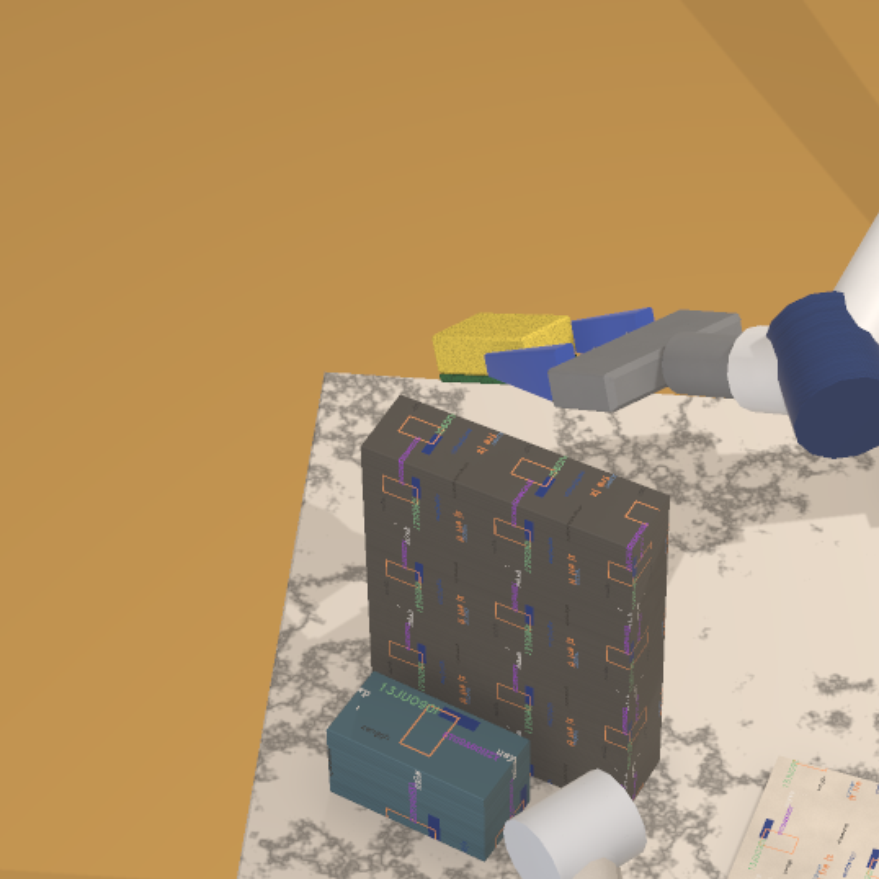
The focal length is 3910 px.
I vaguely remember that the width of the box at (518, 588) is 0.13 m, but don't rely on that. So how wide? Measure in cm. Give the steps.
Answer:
Distance ~ 270.3 cm
Endpoints: (366, 548), (662, 659)
Apparent size = sqrt((662 - 366)**2 + (659 - 548)**2) = 316 px
True size = distance * apparent size / focal length = 270.3 * 316 / 3910 = 21.8 cm
